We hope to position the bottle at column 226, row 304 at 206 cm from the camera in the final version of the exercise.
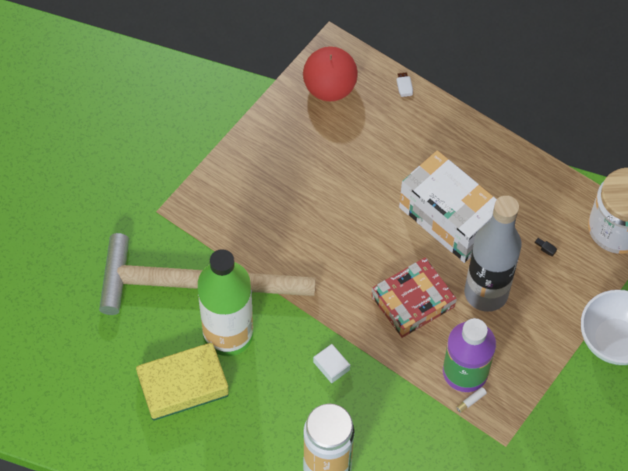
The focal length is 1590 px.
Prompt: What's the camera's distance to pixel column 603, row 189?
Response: ~211 cm

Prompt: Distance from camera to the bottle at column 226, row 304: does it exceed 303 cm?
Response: no

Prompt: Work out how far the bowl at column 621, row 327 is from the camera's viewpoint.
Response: ~212 cm

